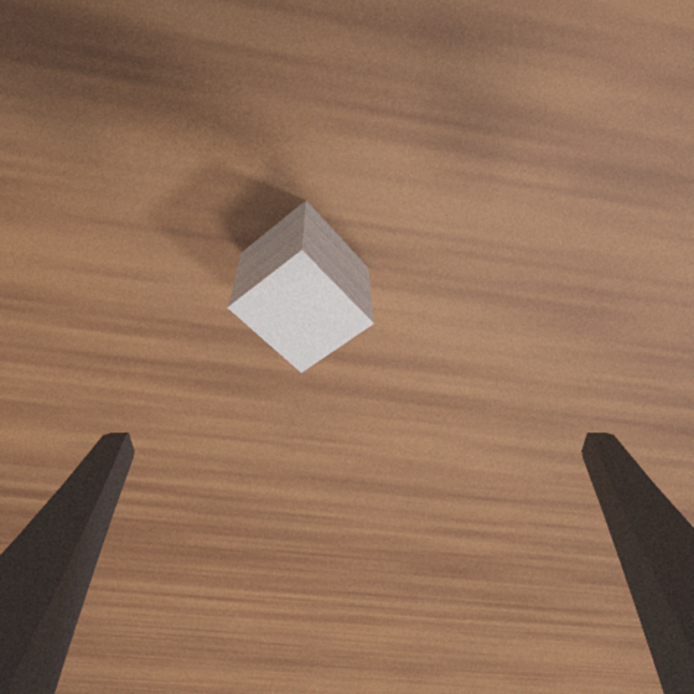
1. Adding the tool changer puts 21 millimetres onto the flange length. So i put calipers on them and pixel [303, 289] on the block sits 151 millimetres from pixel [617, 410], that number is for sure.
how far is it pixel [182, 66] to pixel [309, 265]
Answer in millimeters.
65 millimetres
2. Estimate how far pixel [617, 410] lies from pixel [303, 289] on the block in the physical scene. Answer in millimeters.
151 millimetres
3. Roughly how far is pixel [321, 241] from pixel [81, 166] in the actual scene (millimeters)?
76 millimetres
